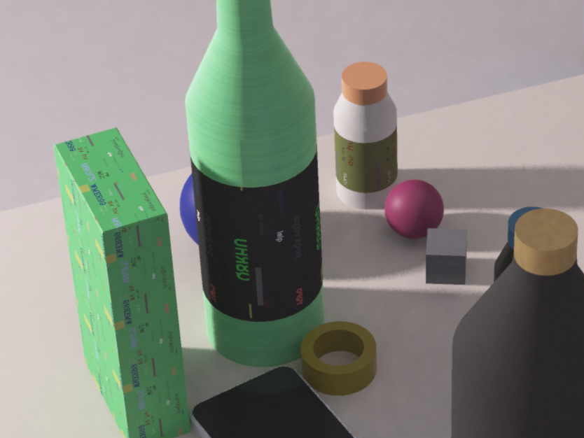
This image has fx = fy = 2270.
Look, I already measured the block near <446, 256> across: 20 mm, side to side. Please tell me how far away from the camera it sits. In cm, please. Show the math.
True span ≈ 2.0 cm (as stated)
Edge pixels: (425, 255), (465, 257)
Span in pixels = √((465 - 425)² + (257 - 255)²) = 40 px
Depth = focal length × true span / span in pixels = 2270 × 2.0 / 40 = 113.5 cm
